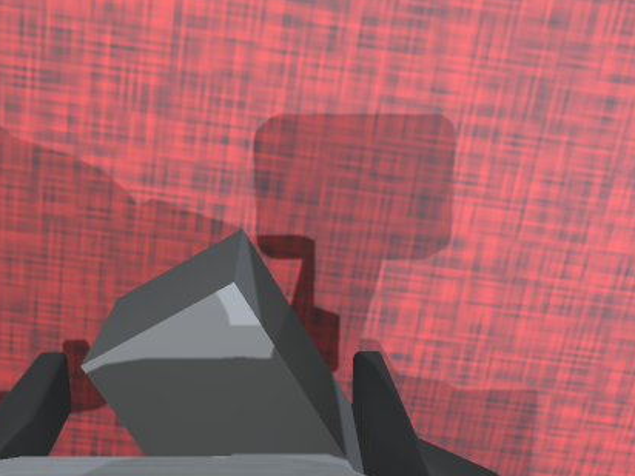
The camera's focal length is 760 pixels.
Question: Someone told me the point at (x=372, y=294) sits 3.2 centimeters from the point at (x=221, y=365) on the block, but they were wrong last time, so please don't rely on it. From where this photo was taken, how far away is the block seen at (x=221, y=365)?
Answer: 12.4 centimeters

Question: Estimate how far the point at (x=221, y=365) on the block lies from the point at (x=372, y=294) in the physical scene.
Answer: 4.1 centimeters

